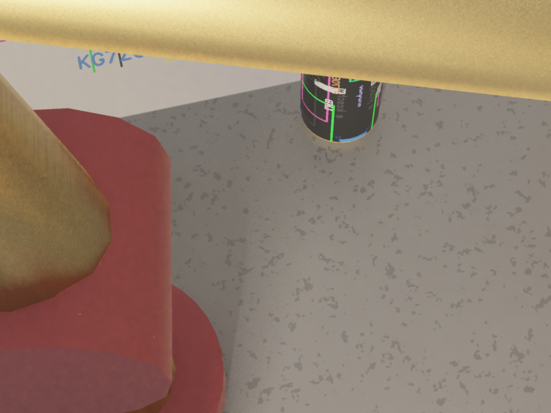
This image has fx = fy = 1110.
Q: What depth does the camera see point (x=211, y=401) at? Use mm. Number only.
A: 624
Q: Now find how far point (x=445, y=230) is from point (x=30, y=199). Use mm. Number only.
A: 368
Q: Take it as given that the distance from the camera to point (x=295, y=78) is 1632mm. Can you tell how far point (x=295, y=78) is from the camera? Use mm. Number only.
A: 1632
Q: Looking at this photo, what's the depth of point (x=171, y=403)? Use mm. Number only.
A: 624
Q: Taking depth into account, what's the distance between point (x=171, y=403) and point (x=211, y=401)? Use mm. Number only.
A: 23
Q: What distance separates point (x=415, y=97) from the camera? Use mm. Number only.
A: 754
